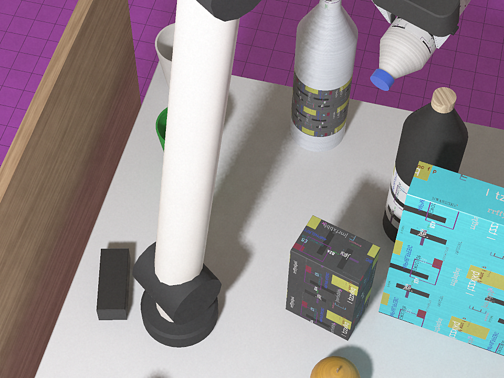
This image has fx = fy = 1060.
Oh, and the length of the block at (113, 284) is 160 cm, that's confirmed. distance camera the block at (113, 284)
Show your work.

160 cm can't be right, so I'll go by the picture.
Actual span ≈ 10.6 cm
Edges: (111, 320), (115, 248)
Apparent span = √((115 - 111)² + (320 - 248)²) = 72 px
Distance from the camera = focal length · actual span / apparent span = 1060 · 10.6 / 72 = 156.1 cm
